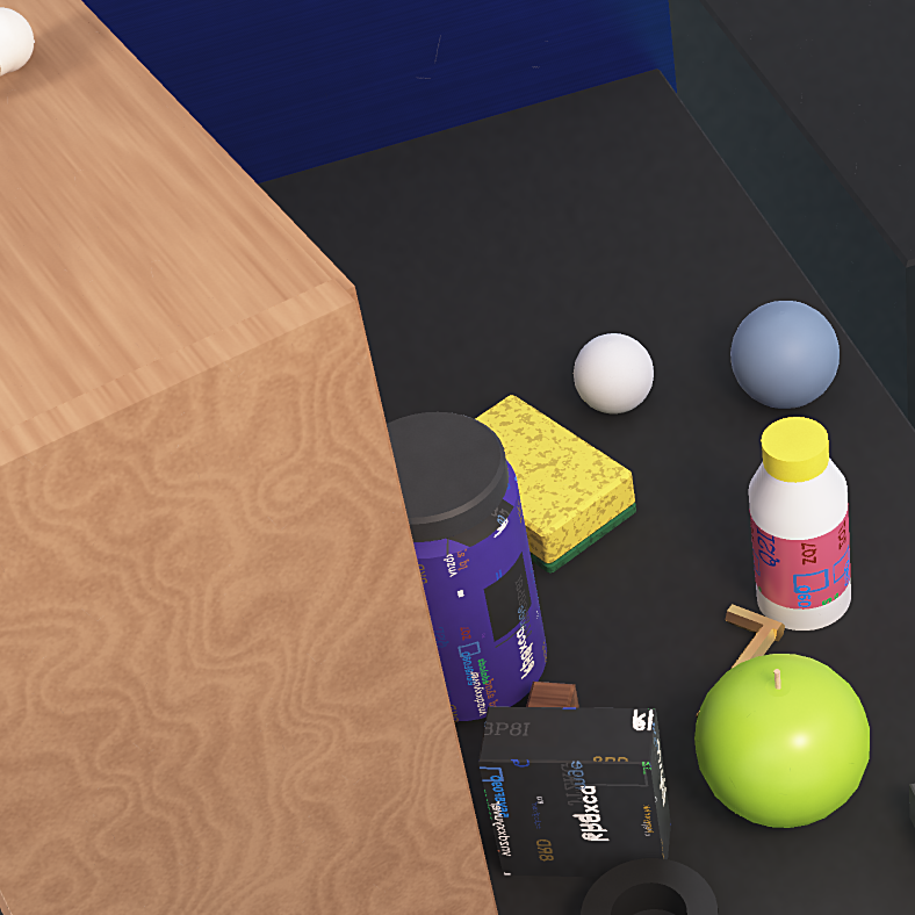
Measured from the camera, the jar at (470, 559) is 0.952 meters away.
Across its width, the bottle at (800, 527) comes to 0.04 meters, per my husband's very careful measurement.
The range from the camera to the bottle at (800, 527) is 0.903 meters.
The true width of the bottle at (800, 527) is 0.04 meters.
